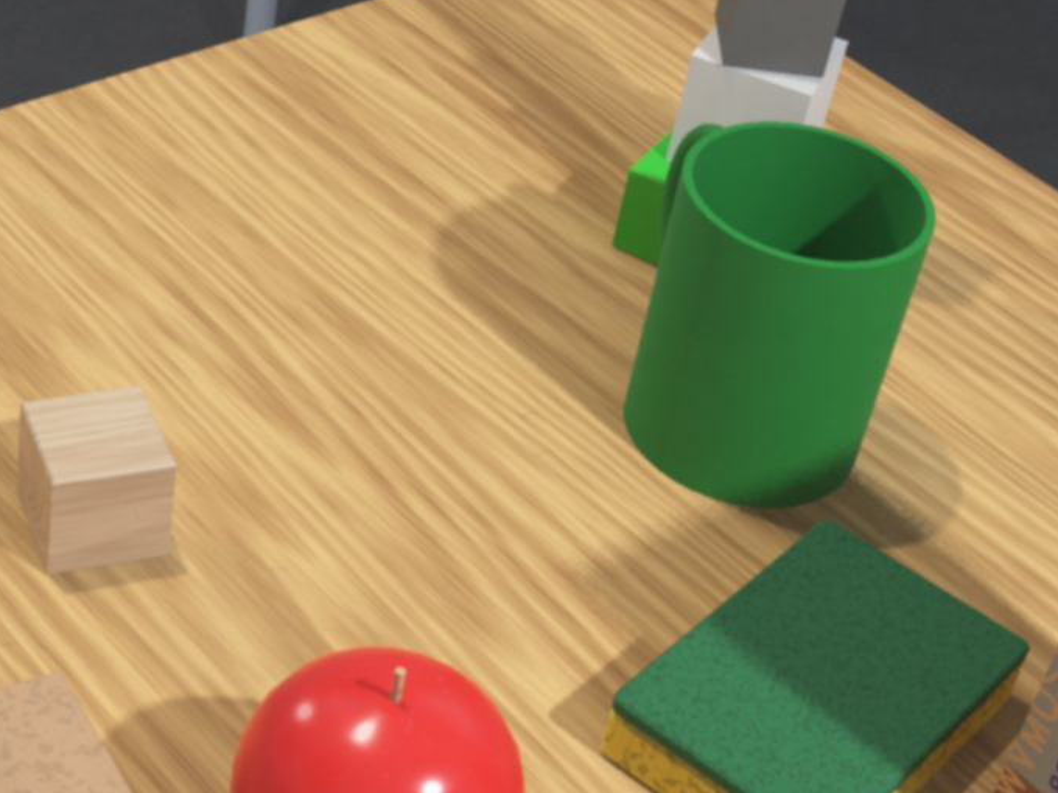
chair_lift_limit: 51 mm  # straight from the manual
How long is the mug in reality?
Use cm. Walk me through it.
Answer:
Depth ≈ 75.3 cm
Opposite edges: (703, 493), (824, 129)
Size in pixels = √((824 - 703)² + (493 - 129)²) = 384 px
Focal length ≈ 2310 px
Actual size = depth × size in pixels / focal length = 75.3 × 384 / 2310 = 12.5 cm
